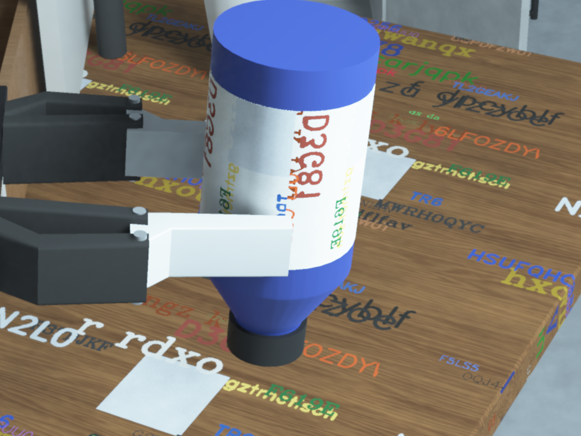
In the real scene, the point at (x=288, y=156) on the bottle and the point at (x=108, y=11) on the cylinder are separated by 893 millimeters, point to point.
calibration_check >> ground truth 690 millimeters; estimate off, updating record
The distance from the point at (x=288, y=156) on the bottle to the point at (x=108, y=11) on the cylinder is 690 millimeters.
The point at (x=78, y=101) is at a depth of 488 millimeters.
